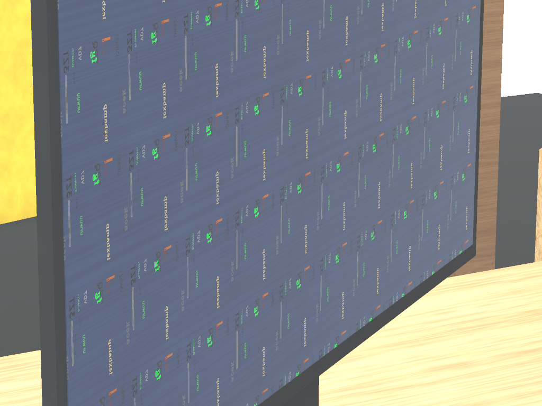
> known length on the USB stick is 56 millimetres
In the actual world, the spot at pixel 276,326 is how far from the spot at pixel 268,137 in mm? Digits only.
114
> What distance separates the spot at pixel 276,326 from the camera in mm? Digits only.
1075
